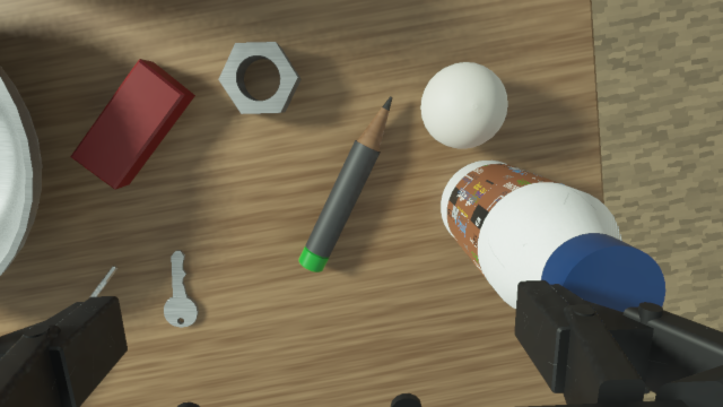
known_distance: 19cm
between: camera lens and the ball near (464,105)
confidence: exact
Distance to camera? The answer is 19cm.
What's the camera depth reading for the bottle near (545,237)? The camera is 14cm from the bottle near (545,237).
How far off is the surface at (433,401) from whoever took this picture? It's 26cm away.
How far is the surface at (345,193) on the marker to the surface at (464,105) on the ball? It comes to 7cm.
